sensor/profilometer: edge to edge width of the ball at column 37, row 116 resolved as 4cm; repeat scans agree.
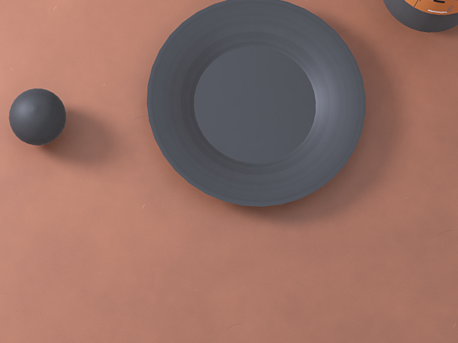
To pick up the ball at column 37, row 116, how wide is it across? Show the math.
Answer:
Physical span ≈ 4.0 cm, as given
No estimate is needed, so the answer is 4.0 cm.
